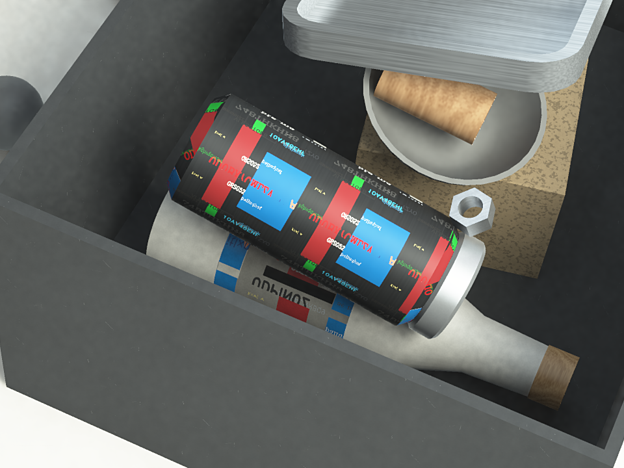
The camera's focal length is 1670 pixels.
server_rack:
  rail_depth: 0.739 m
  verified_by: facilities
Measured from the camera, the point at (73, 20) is 1.029 m away.
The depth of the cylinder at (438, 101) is 0.843 m.
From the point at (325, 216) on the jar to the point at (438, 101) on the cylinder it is 0.094 m.
